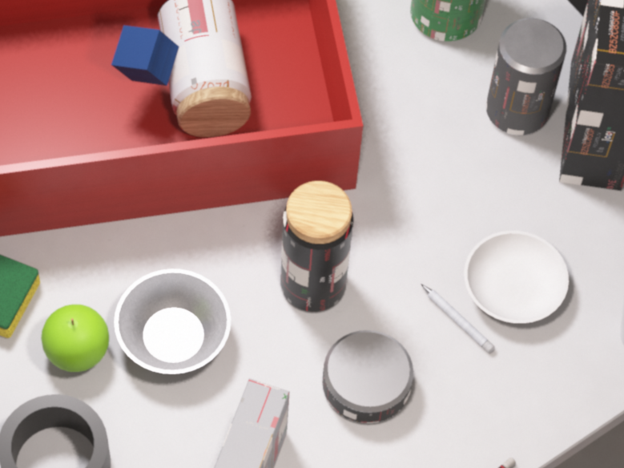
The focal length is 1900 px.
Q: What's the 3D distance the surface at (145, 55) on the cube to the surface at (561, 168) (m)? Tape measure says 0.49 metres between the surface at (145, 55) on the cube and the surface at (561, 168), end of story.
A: 0.49
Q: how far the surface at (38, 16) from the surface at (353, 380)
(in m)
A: 0.6
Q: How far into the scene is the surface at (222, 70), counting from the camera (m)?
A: 2.13
